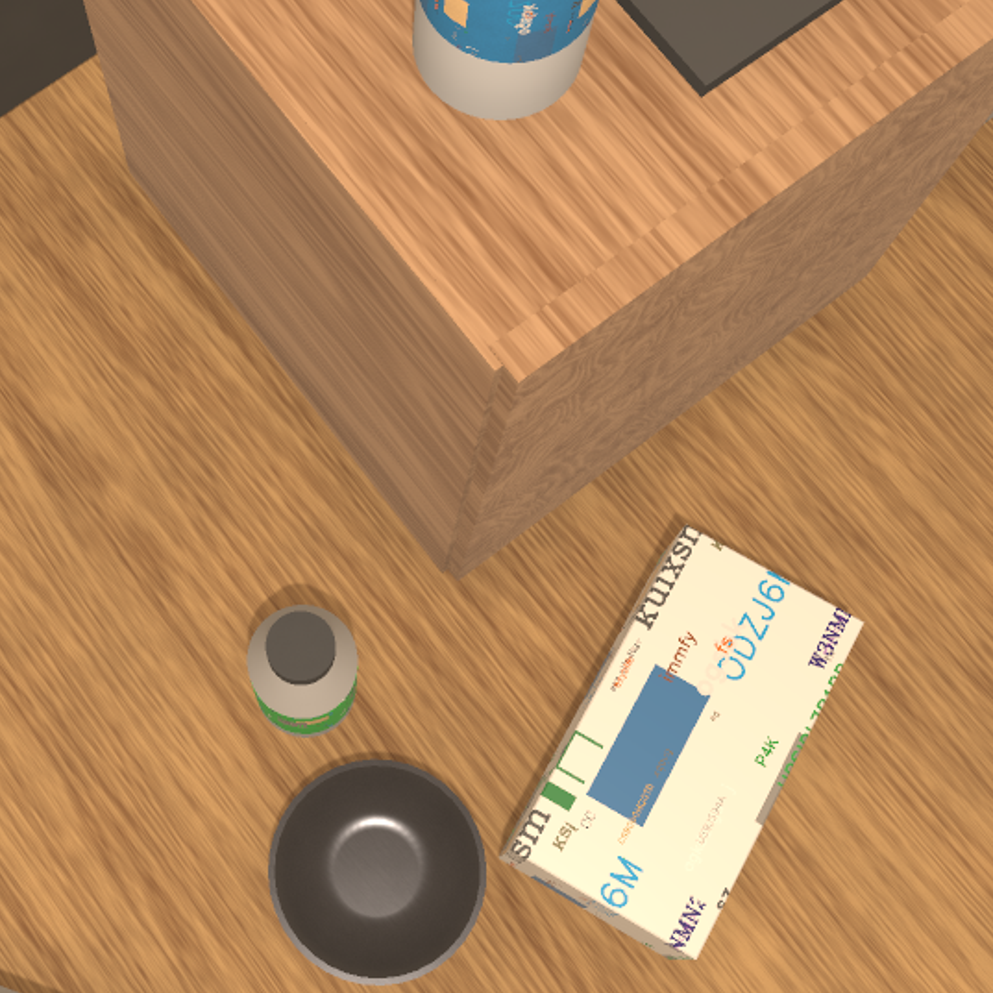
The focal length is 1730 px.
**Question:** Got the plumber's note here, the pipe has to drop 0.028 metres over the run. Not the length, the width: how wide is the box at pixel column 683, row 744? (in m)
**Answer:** Measured across, the box at pixel column 683, row 744 comes to 0.093 metres.

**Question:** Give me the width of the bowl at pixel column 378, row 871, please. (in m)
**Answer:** Width-wise, the bowl at pixel column 378, row 871 comes in at 0.1 metres.

